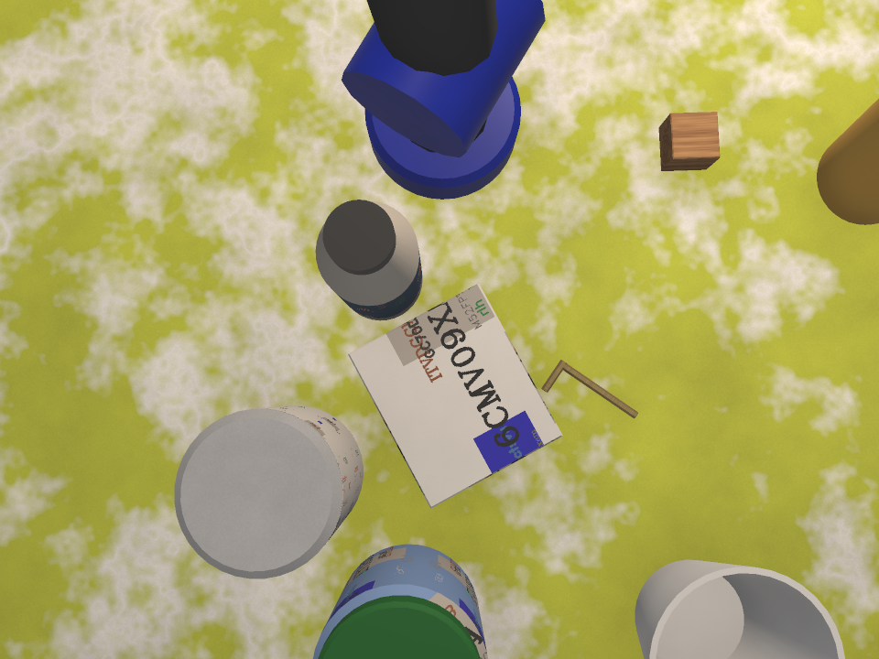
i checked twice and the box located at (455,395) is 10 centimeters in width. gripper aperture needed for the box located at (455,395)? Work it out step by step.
Actual size = 10.0 cm (given)
So the width is 10.0 cm.
